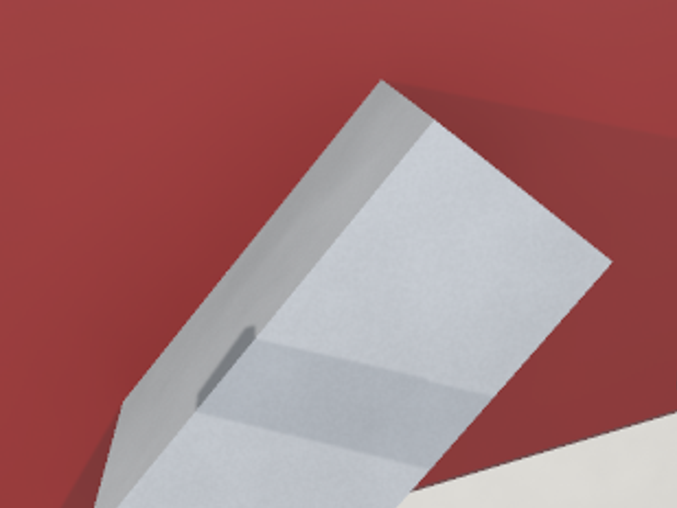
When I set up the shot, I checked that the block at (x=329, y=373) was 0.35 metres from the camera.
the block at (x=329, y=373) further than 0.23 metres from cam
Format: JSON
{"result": true}
